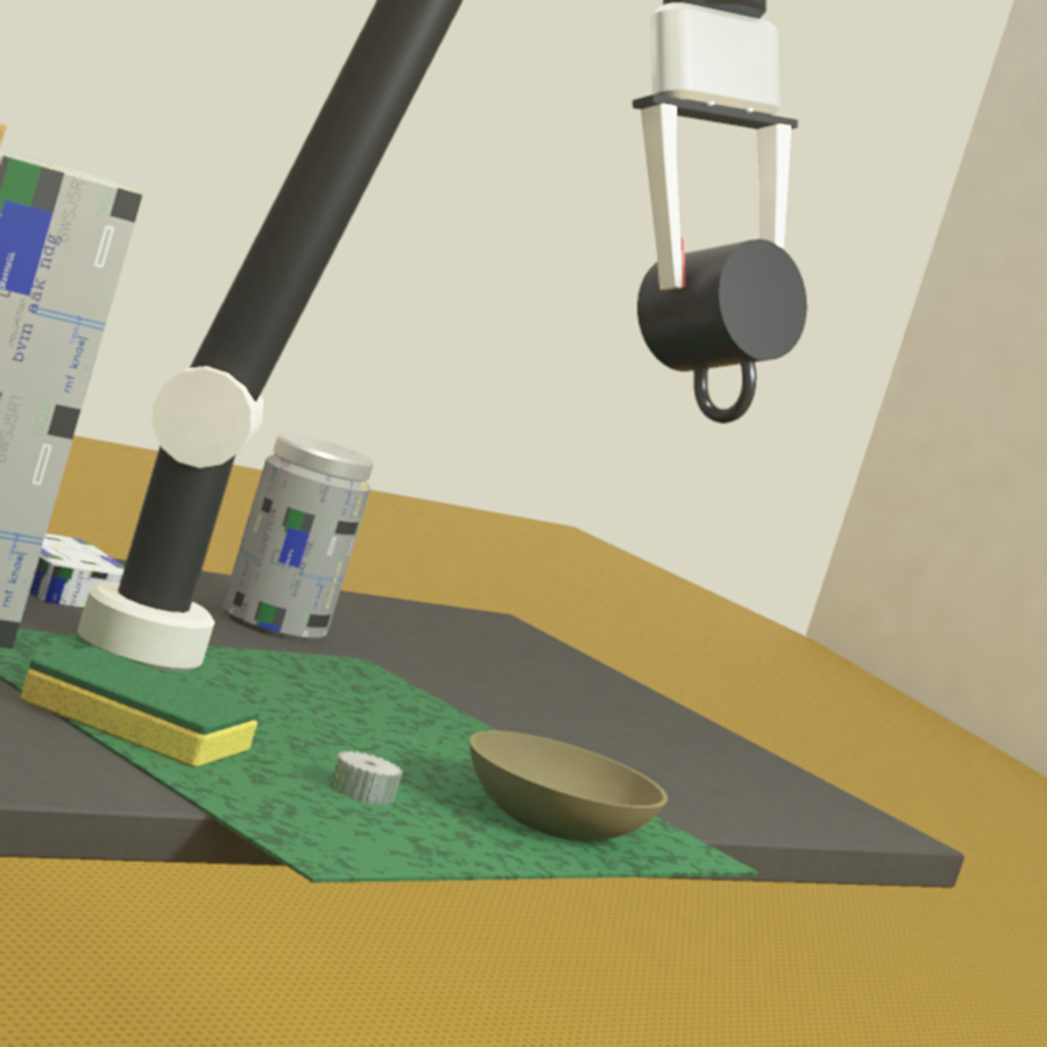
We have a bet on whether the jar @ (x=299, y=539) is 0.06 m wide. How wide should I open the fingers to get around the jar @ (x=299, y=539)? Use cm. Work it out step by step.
Depth ≈ 168.7 cm
Edges: (247, 523), (350, 554)
Size in pixels = √((350 − 247)² + (554 − 523)²) = 108 px
Focal length ≈ 2330 px
True size = depth × size in pixels ÷ focal length = 168.7 × 108 ÷ 2330 = 7.8 cm
